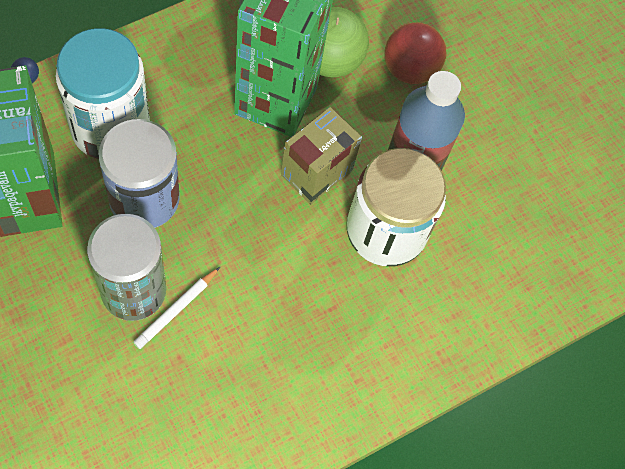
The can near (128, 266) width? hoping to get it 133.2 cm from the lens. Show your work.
Depth ≈ 90.2 cm
Opposite edges: (94, 276), (162, 259)
Size in the image = √((162 − 94)² + (276 − 259)²) = 70 px
Focal length ≈ 1010 px
Real size = depth × size in the image / focal length = 90.2 × 70 / 1010 = 6.3 cm
